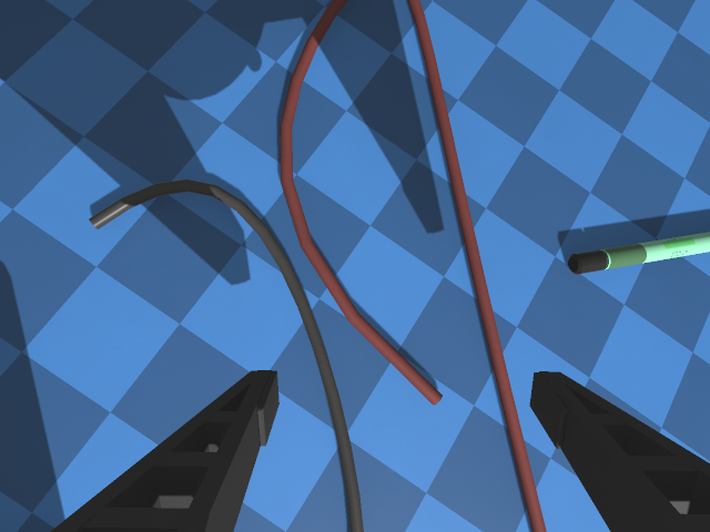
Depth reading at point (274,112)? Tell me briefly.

Its depth is about 14.7cm.

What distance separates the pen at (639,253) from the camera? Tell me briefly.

Its depth is about 15cm.

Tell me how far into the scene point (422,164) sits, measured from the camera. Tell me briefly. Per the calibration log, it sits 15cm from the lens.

From what you told me, 15cm.

